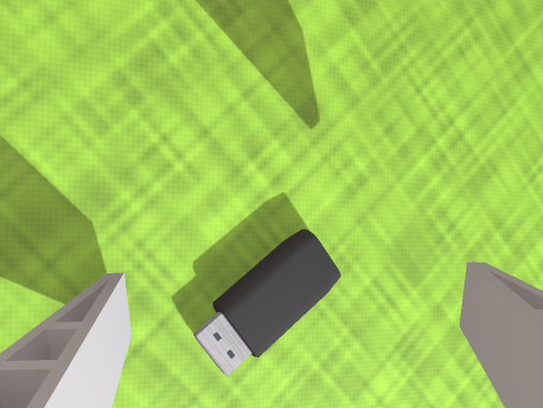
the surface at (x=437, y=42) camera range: 18.3 cm
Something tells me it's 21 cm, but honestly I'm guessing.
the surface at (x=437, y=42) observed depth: 18.3 cm
